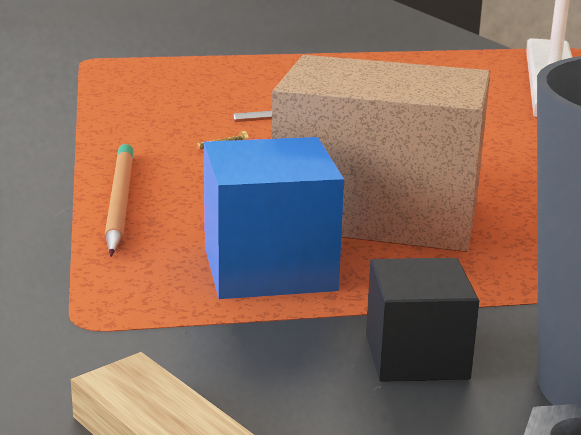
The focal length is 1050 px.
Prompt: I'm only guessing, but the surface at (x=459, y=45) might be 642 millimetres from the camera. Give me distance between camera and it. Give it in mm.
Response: Approx. 813 millimetres.

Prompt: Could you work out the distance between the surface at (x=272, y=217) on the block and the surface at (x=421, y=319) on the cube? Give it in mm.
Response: Approx. 82 millimetres.

